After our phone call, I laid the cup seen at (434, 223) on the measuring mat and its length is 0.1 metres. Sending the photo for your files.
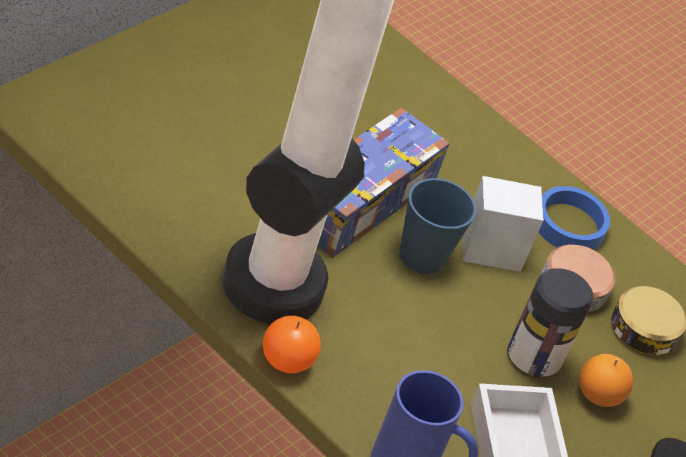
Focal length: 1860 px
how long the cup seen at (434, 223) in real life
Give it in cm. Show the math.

True size = 10.0 cm (from the question)
So the length is 10.0 cm.
